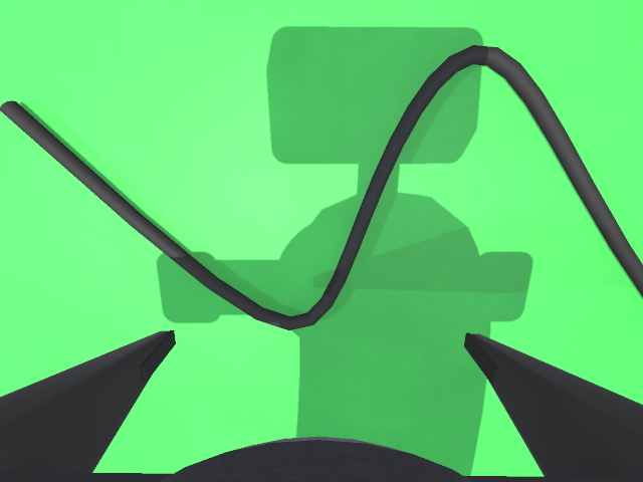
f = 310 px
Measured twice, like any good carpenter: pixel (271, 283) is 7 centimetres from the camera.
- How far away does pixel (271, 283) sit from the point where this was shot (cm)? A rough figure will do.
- 7 centimetres, as you mentioned.
